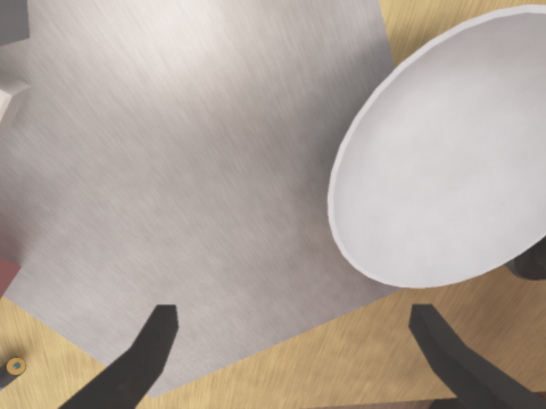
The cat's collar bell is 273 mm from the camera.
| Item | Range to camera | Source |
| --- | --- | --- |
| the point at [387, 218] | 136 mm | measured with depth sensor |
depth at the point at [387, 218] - 136 mm
